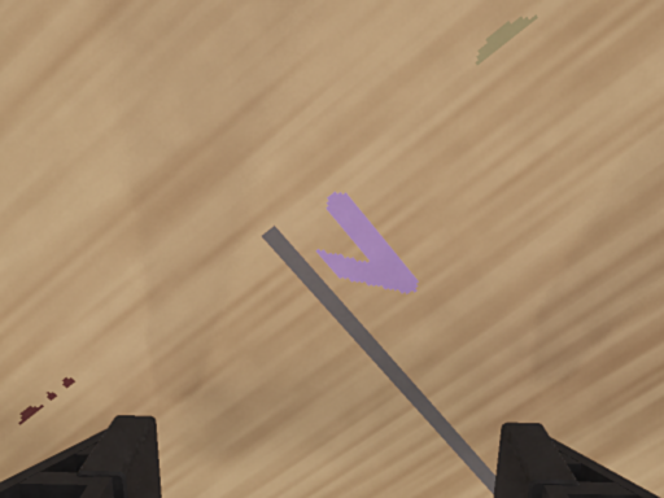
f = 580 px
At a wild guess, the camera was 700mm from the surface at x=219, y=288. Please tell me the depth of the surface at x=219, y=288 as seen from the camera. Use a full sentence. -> Relative to the camera, the surface at x=219, y=288 sits at a depth of 119mm.
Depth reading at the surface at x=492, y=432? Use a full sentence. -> Measured from the camera, the surface at x=492, y=432 is 133mm away.
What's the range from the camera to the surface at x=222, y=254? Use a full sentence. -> The distance between the lens and the surface at x=222, y=254 is 116mm.
